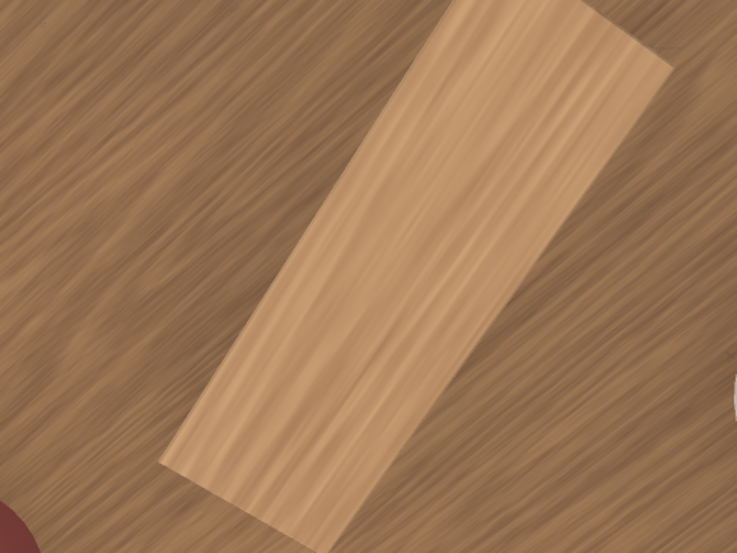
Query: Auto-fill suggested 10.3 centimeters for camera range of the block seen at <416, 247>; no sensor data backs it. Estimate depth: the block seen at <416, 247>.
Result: 11.9 centimeters.
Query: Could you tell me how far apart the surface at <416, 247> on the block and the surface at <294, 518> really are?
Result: 5.6 centimeters.
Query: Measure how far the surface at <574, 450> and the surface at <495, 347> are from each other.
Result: 2.9 centimeters.
